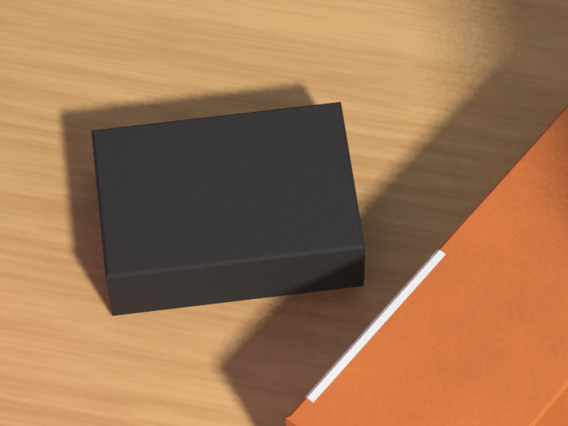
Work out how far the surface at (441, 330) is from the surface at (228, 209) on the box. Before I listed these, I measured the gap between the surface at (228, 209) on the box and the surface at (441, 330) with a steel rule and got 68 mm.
68 mm.
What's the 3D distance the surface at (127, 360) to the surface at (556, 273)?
About 110 mm.
